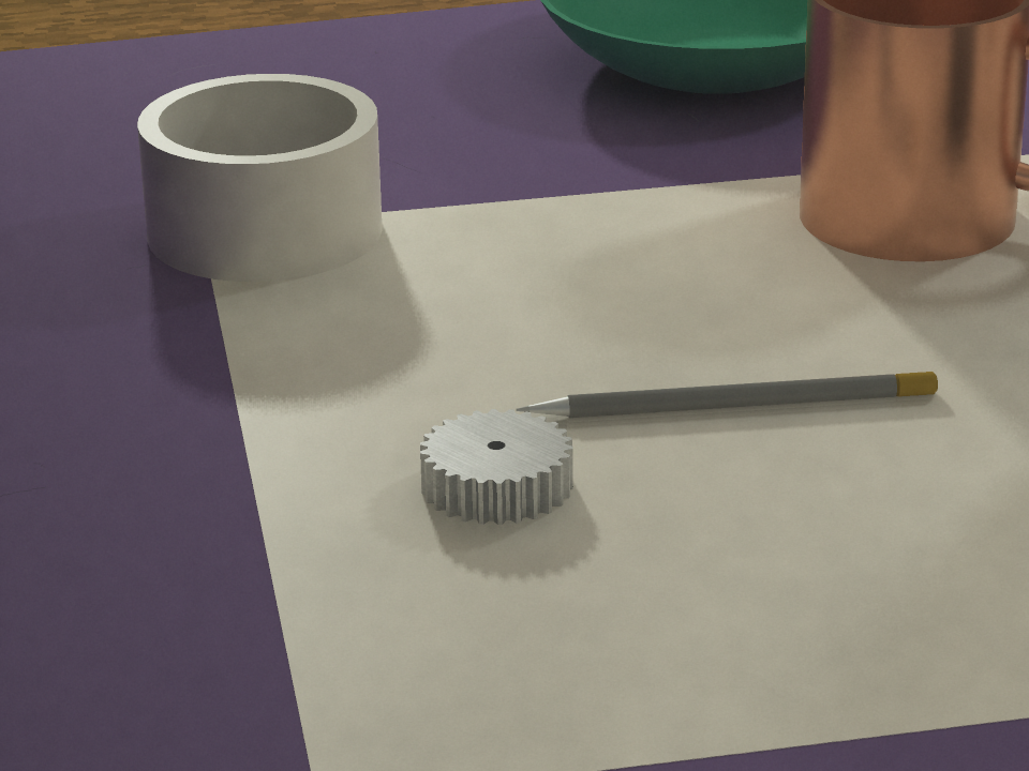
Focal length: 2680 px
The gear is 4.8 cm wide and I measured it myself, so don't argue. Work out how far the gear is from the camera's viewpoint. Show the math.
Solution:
Real size ≈ 4.8 cm (as stated)
Edge pixels: (421, 466), (572, 466)
Apparent size = 572 − 421 = 151 px
Depth = focal length × real size / apparent size = 2680 × 4.8 / 151 = 85.2 cm
